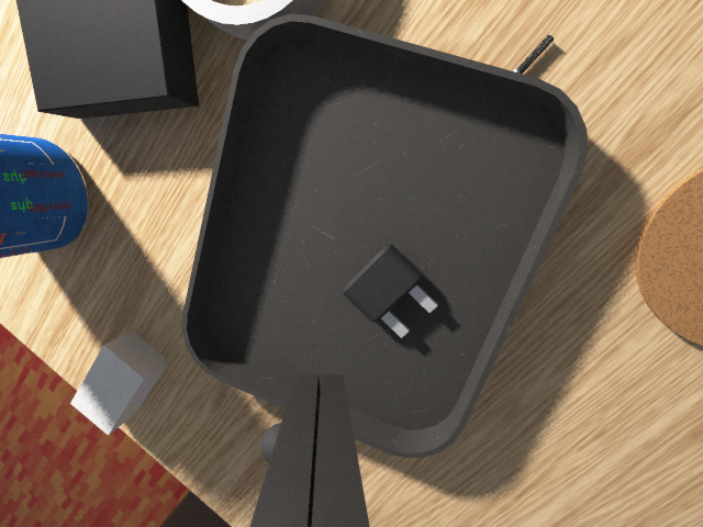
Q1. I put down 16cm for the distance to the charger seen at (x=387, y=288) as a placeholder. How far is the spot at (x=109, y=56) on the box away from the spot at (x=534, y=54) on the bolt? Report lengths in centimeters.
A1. ~21.7cm

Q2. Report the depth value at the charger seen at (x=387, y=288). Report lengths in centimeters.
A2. ~21cm

